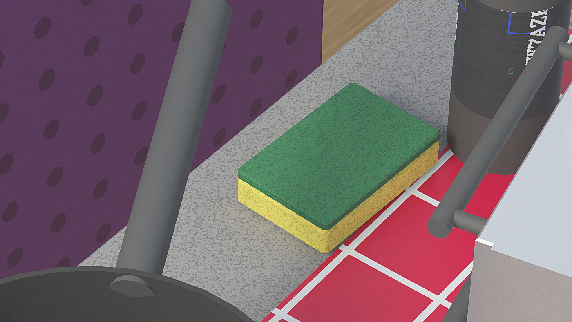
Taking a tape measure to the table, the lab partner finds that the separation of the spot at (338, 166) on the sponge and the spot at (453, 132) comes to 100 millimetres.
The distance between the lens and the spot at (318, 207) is 1481 millimetres.
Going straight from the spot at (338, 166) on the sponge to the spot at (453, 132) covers 100 millimetres.
